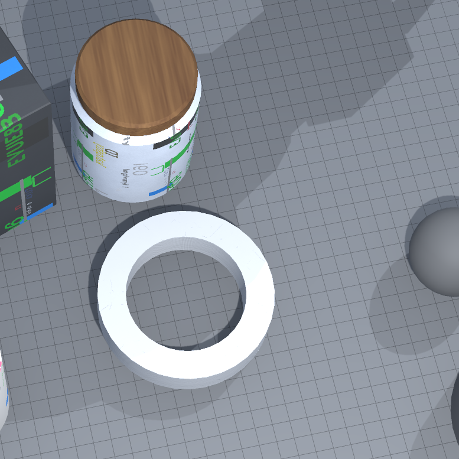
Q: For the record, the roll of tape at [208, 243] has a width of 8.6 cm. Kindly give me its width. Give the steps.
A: Real span ≈ 8.6 cm (as stated)
No estimate is needed, so the answer is 8.6 cm.
